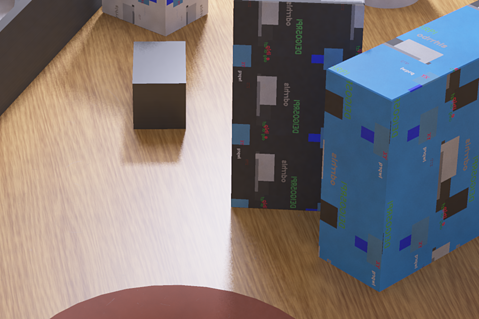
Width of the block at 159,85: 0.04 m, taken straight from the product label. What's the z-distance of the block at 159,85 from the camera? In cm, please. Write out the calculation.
Actual size = 4.0 cm (from the question)
Endpoints: (132, 85), (185, 85)
Size in the image = 185 - 132 = 53 px
Focal length ≈ 1810 px
Depth = focal length · actual size / size in the image = 1810 · 4.0 / 53 = 136.6 cm
